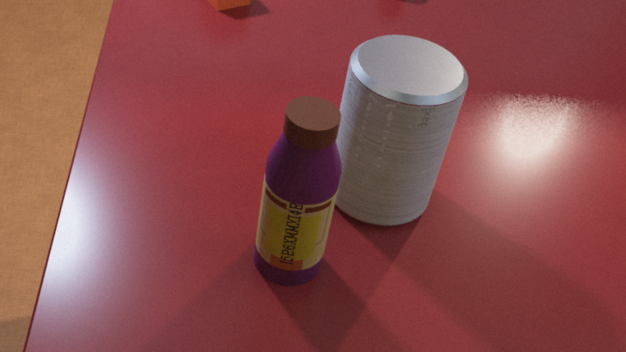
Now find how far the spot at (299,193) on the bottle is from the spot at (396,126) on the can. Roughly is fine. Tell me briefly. Estimated: 8 centimeters.
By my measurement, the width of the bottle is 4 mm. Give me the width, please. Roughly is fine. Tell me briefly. About 4 centimeters, going by the photo. Is 4 mm a typo?
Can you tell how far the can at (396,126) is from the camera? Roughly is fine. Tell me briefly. 46 centimeters, roughly.
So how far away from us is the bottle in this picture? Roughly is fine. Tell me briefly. That's 42 centimeters.
